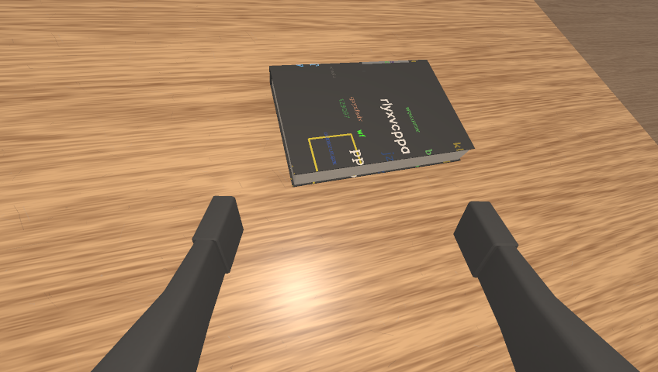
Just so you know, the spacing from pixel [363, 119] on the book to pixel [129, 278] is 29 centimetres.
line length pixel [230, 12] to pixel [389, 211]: 39 centimetres
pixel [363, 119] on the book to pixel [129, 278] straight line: 29 centimetres
